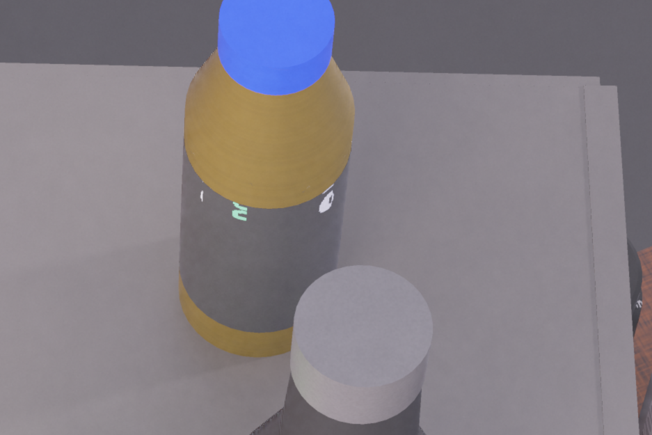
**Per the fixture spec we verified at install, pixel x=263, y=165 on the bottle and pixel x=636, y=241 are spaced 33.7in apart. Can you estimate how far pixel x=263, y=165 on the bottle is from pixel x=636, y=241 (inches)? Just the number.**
33.7

